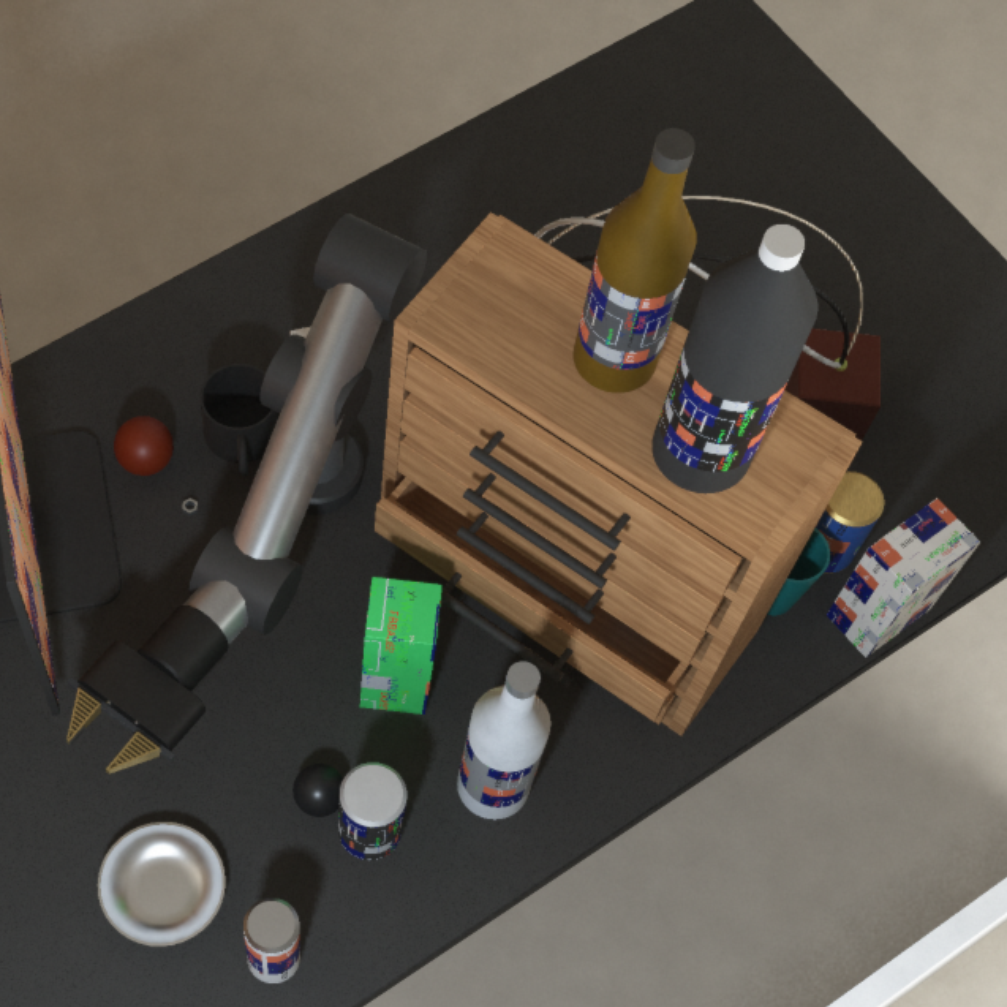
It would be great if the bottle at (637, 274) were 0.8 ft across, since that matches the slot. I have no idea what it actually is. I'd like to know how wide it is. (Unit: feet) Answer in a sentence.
I'd estimate 0.2 ft.

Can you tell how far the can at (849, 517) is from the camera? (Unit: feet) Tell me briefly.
Around 6.3 ft.

